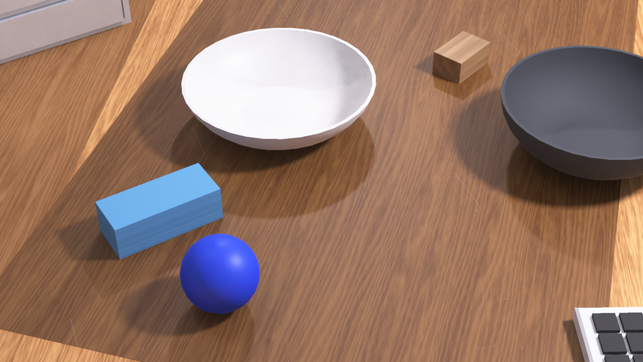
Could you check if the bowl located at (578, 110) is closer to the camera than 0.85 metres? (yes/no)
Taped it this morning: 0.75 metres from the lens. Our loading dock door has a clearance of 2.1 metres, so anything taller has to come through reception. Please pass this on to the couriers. Yes
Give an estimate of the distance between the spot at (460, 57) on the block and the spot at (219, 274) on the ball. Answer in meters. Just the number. 0.3
